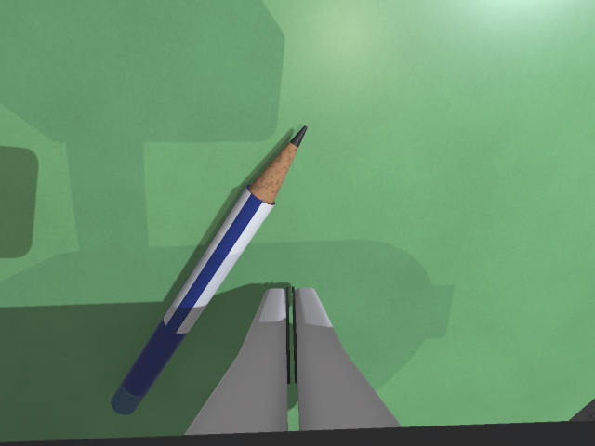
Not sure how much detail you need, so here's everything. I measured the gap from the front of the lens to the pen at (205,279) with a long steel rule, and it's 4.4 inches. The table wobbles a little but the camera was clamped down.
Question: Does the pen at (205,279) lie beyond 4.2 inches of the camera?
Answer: yep

